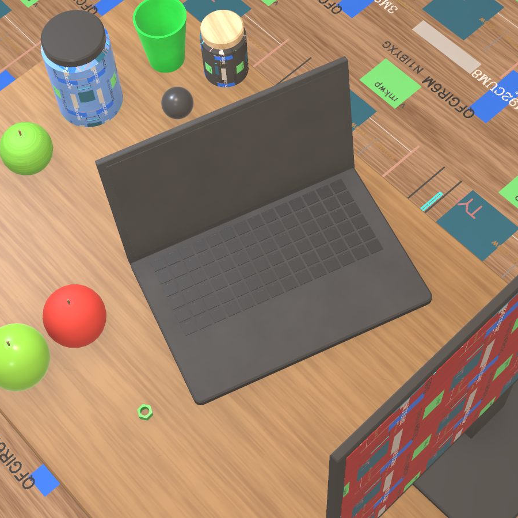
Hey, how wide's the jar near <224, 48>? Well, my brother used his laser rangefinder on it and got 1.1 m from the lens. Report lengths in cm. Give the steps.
Distance ≈ 110.0 cm (your figure)
Opposite edges: (201, 50), (246, 46)
Span in the image = √((246 − 201)² + (50 − 46)²) = 45 px
Focal length ≈ 1160 px
Physical span = distance × span in the image ÷ focal length = 110.0 × 45 ÷ 1160 = 4.3 cm
